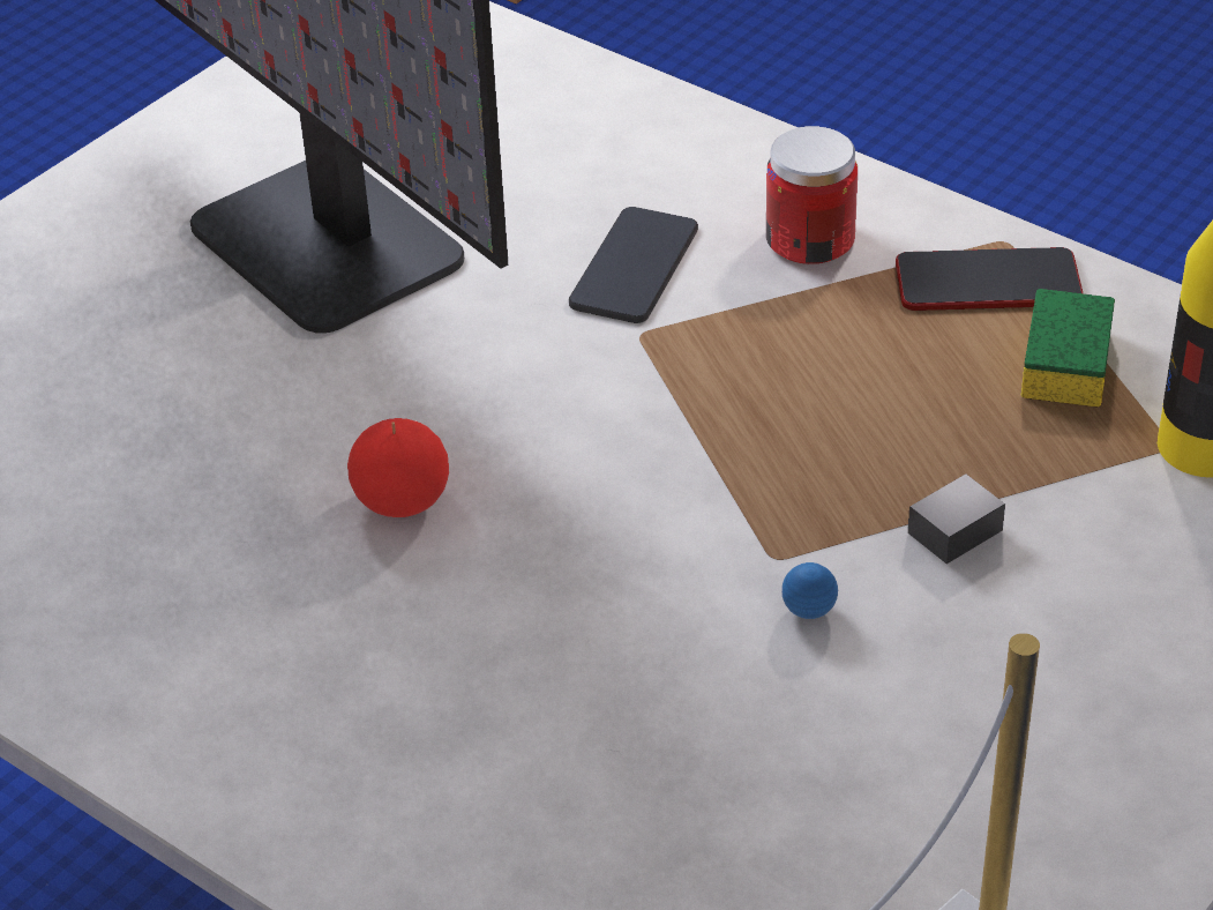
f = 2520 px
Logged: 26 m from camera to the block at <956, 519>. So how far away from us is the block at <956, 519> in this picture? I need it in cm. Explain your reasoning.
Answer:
26 m can't be right, so I'll go by the picture.
Real size: about 6.9 cm
Edges: (918, 541), (994, 495)
Size in pixels = sqrt((994 - 918)^2 + (541 - 495)^2) = 89 px
Distance = focal length * real size / size in pixels = 2520 * 6.9 / 89 = 195.4 cm
